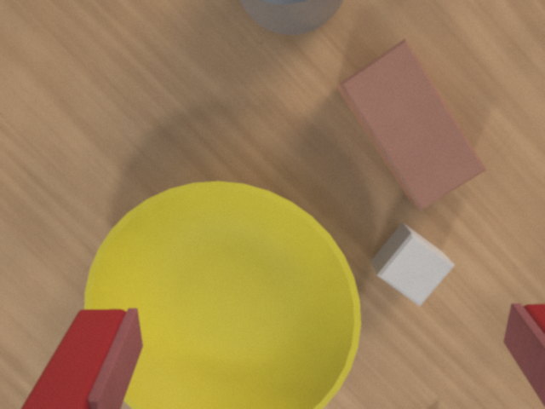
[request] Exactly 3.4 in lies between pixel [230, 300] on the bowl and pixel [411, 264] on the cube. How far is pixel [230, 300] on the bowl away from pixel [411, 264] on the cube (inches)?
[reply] 3.4
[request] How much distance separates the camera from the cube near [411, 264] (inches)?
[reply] 8.4
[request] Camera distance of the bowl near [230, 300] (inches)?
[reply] 9.6
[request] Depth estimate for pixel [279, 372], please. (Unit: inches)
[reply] 9.6
